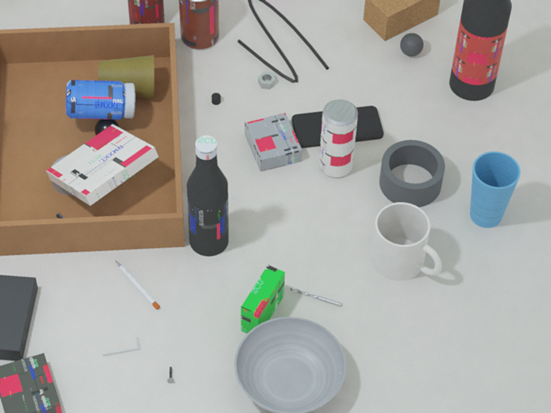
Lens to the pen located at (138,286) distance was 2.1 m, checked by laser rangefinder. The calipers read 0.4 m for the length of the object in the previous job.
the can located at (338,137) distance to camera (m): 2.2
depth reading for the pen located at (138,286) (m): 2.1
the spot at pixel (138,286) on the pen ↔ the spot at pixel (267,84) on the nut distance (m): 0.5
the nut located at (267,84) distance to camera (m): 2.3
